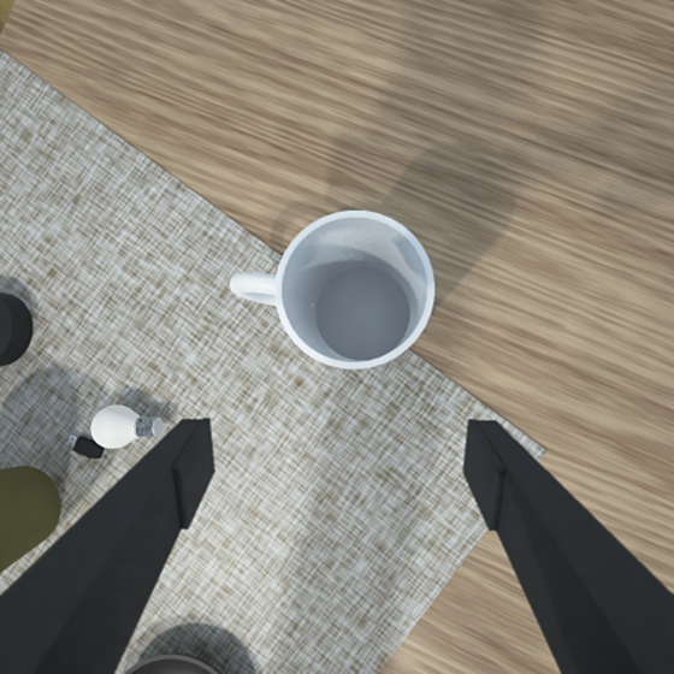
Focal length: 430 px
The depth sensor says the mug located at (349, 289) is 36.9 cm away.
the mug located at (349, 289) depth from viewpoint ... 36.9 cm.
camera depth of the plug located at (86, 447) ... 38.2 cm.
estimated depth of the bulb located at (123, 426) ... 35.6 cm.
